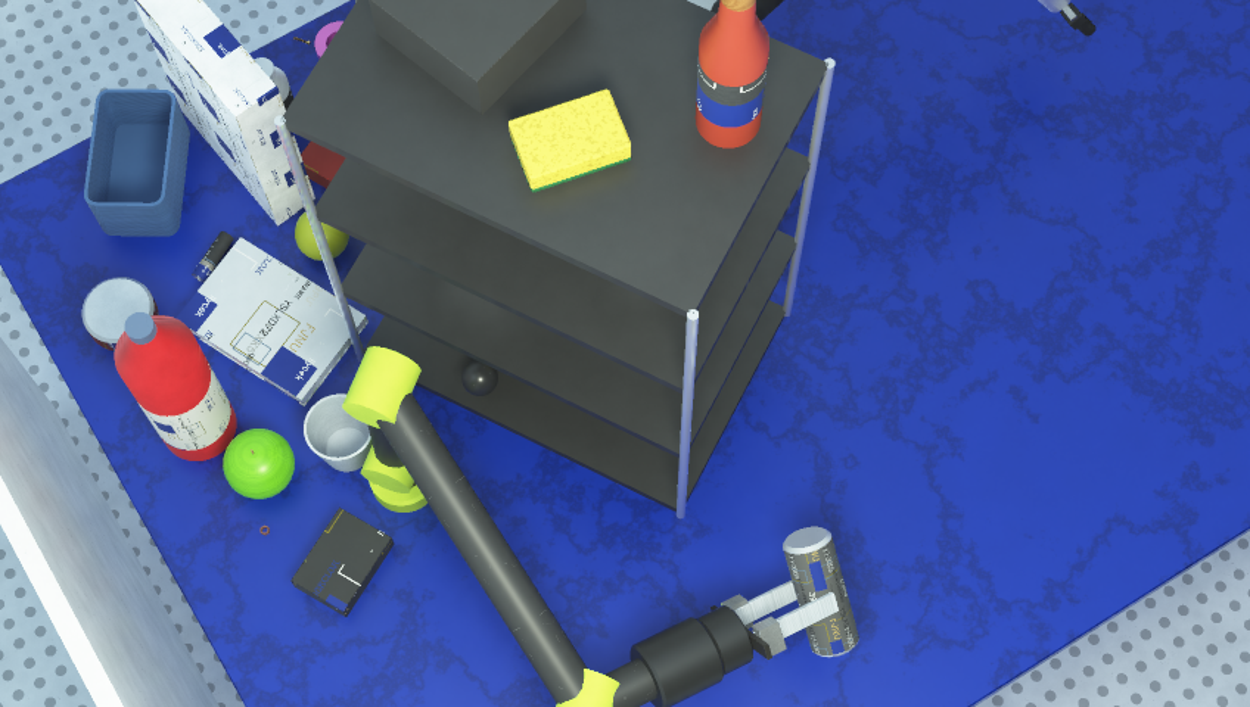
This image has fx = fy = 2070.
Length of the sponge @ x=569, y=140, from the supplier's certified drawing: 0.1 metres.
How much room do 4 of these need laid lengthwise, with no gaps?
It works out to 0.4 metres.

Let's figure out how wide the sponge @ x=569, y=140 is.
0.07 metres

